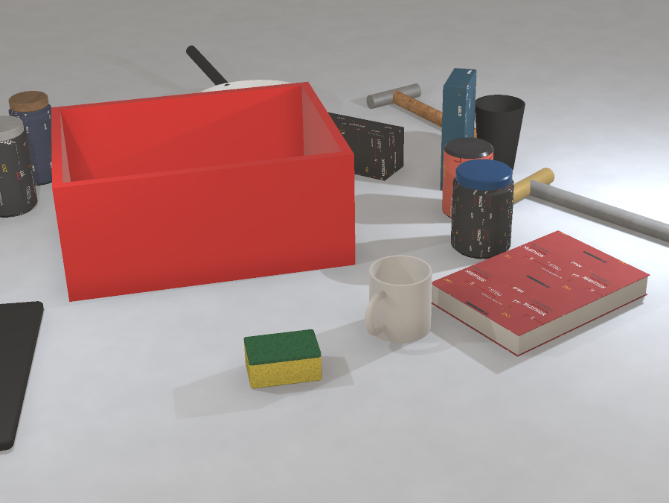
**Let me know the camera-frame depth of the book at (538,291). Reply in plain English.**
56.4 inches or so.

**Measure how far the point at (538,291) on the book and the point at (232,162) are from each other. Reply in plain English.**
My estimate is 22.6 inches.

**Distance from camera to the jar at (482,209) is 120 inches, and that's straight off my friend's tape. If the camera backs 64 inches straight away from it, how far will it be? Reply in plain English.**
Going by the figure you gave, it's 184 inches.

